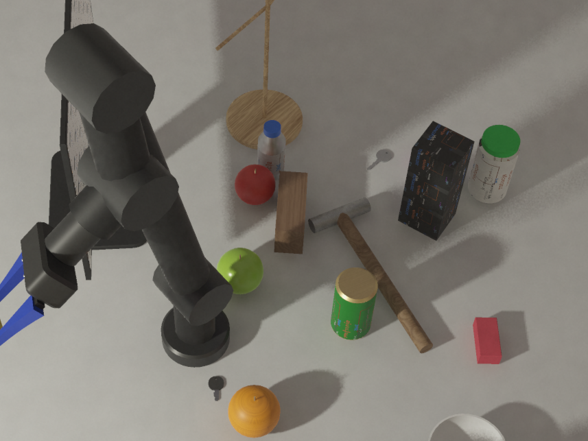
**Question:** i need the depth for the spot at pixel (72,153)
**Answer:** ~154 cm.

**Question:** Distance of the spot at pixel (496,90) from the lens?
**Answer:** ~219 cm.

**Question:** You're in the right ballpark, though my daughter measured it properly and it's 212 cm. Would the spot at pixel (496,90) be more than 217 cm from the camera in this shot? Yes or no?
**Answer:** No.

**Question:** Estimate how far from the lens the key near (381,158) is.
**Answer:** ~201 cm.

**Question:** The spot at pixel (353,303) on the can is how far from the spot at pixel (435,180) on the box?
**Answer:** ~25 cm.

